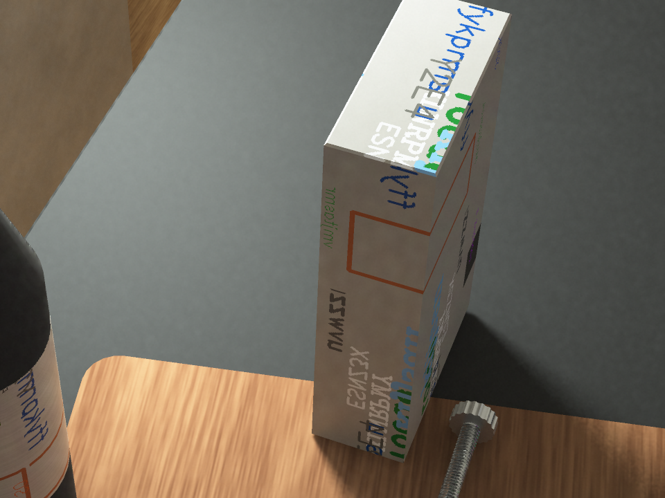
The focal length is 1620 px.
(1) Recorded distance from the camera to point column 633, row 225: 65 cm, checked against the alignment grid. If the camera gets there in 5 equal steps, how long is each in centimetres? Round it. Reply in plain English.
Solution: That would be 13 cm.
